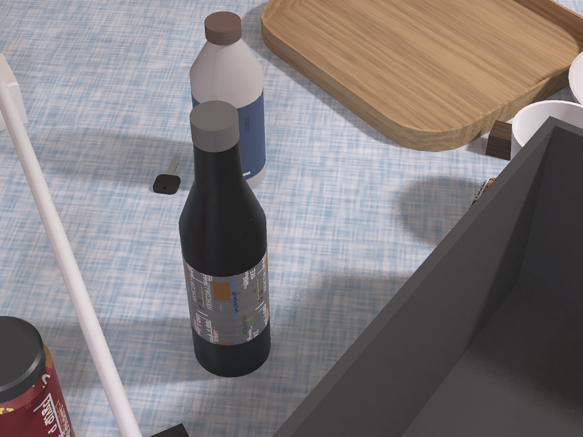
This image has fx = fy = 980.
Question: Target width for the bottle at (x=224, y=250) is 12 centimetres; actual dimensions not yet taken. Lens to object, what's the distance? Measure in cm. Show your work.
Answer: Physical size ≈ 5.8 cm
Opposite edges: (180, 240), (266, 237)
Apparent size = √((266 - 180)² + (240 - 237)²) = 86 px
Depth = focal length × physical size / apparent size = 980 × 5.8 / 86 = 66.1 cm
